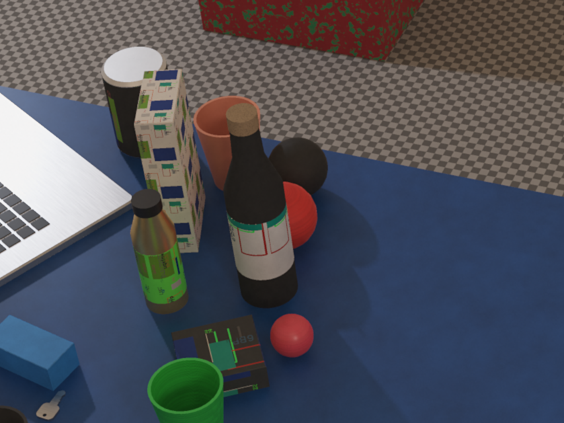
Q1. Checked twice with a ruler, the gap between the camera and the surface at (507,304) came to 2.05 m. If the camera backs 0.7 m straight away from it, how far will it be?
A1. 2.75 m

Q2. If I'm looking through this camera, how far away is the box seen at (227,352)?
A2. 1.99 m

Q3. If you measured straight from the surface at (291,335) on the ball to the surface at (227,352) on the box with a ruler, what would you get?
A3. 0.08 m

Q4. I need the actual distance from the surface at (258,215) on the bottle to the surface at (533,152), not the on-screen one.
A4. 1.61 m

